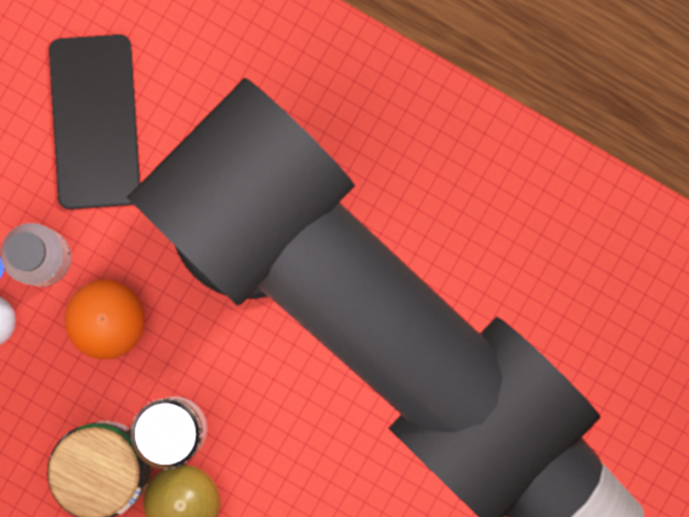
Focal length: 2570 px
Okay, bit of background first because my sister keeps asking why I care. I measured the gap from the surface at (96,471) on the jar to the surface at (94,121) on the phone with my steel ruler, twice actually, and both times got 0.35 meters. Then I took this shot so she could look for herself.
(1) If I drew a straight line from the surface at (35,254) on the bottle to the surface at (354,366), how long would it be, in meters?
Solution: About 0.5 meters.
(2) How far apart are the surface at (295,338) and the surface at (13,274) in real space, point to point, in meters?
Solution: About 0.29 meters.
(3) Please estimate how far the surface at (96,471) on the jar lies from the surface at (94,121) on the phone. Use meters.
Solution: 0.35 meters.
